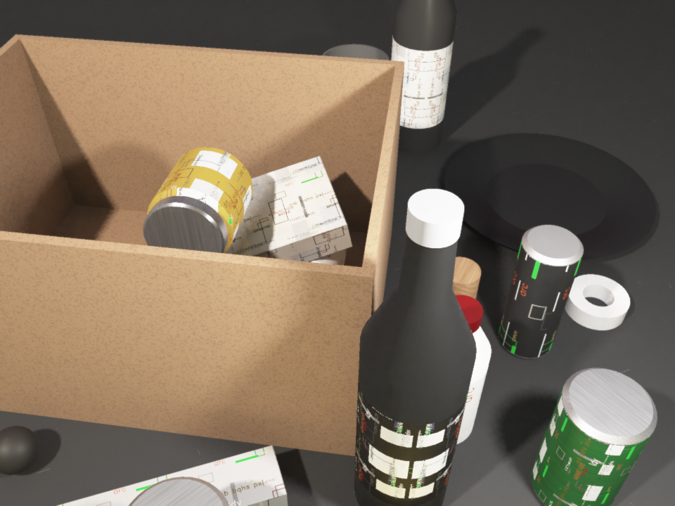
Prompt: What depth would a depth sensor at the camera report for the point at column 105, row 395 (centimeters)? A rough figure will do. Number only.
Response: 58

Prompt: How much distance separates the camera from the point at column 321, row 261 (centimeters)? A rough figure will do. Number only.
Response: 67

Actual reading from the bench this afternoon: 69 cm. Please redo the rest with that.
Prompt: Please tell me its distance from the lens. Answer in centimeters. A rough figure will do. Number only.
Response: 69

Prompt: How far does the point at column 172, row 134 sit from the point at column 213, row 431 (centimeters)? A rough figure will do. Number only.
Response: 34

